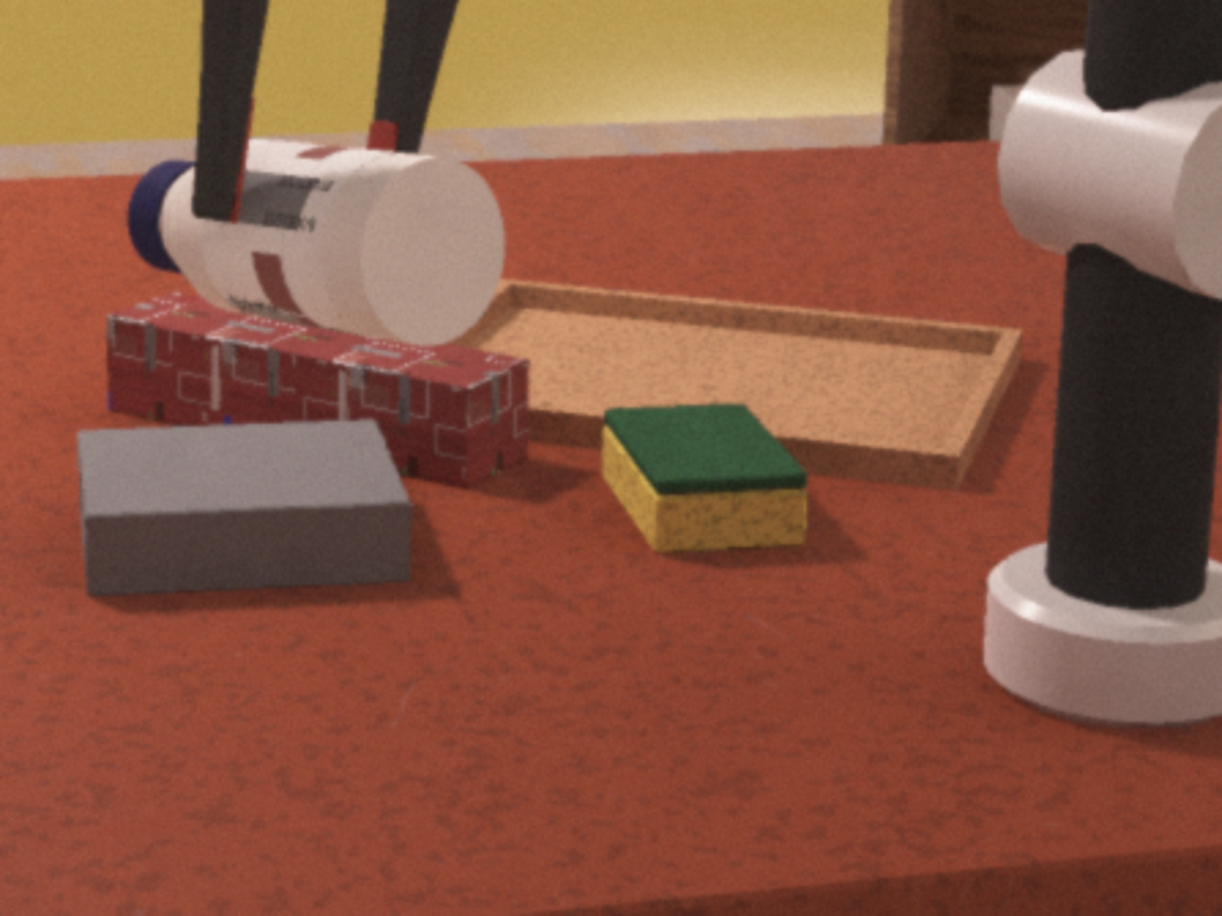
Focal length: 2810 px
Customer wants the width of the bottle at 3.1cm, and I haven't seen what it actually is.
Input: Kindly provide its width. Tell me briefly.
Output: 4.4cm, roughly.
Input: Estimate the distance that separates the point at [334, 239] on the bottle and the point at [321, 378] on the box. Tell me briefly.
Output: They're about 48.2cm apart.
